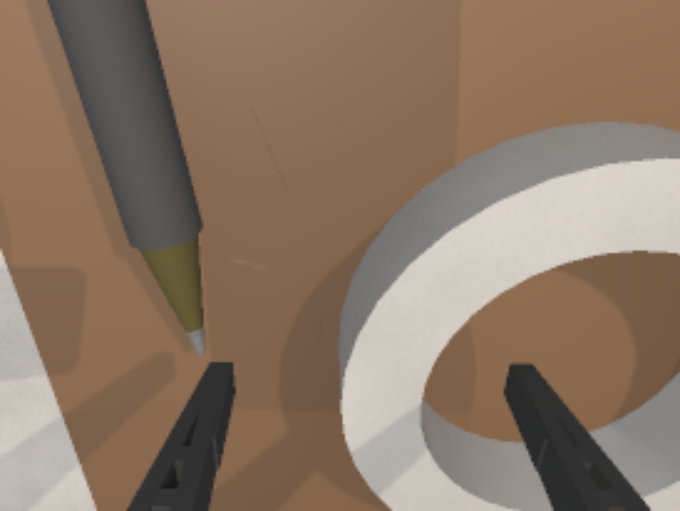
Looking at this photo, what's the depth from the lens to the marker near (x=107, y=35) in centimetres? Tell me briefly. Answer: Approximately 9.3 cm.
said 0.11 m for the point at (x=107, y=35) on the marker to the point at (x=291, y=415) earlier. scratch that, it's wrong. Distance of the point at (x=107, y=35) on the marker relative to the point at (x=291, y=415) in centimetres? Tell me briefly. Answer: Approximately 10.5 cm.
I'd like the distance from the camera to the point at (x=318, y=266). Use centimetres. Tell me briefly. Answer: 13.2 cm, roughly.
